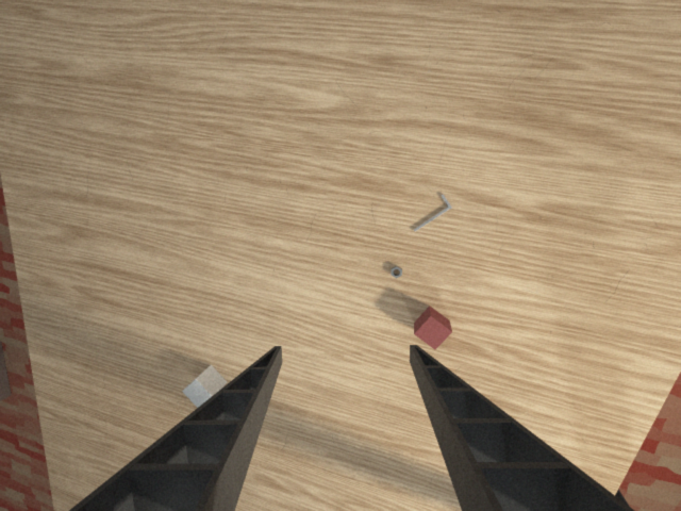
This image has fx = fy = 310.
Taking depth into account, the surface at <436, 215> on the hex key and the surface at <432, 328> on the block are 0.13 m apart.
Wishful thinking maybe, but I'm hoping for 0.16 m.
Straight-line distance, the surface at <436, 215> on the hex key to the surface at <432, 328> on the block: 0.13 m.
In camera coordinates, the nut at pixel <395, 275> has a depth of 0.382 m.
